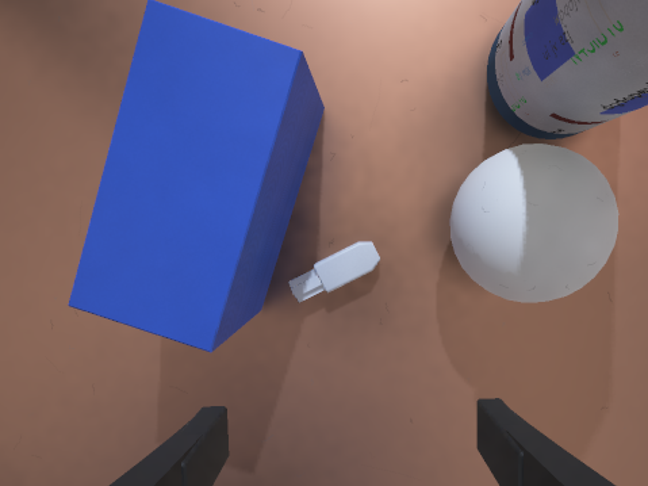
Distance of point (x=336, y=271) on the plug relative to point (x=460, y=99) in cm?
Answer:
Approximately 10.3 centimetres.
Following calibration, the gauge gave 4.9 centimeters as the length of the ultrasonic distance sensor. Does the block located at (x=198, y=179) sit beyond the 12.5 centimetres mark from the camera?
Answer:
Yep.
